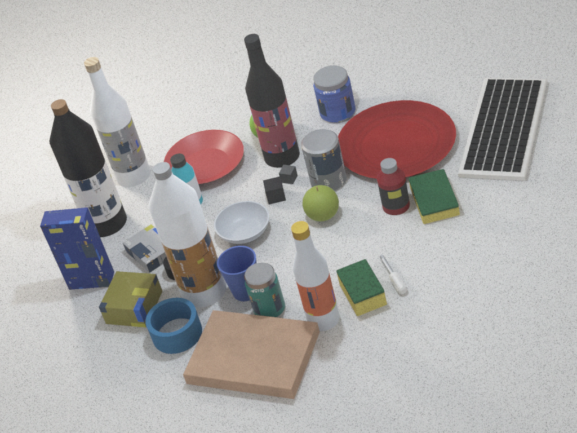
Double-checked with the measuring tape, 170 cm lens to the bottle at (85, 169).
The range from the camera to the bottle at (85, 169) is 170 cm.
